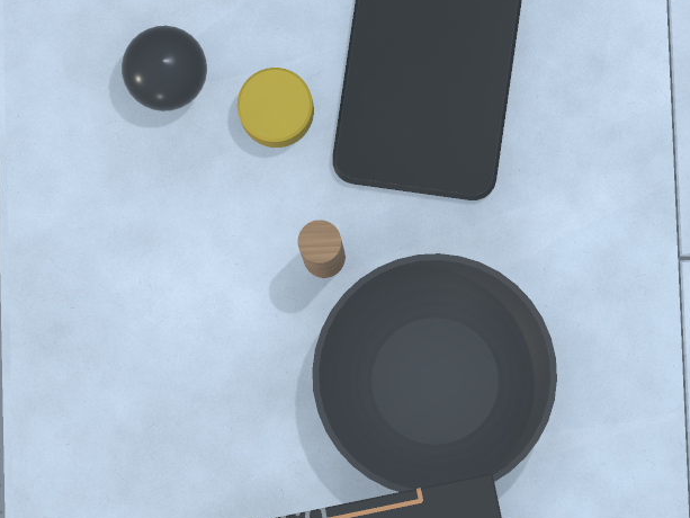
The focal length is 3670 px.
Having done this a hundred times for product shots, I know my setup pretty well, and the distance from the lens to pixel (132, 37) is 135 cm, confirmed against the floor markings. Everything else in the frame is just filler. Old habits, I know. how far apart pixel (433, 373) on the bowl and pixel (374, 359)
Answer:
Roughly 2 cm
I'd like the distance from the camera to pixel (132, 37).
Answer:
135 cm
